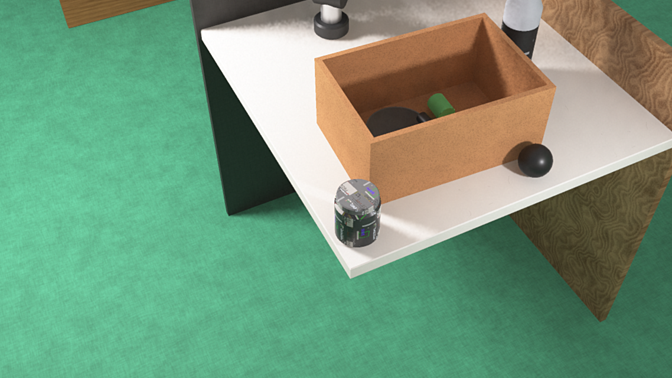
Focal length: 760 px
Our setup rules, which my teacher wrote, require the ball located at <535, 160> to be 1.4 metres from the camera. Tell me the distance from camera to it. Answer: approx. 1.44 metres
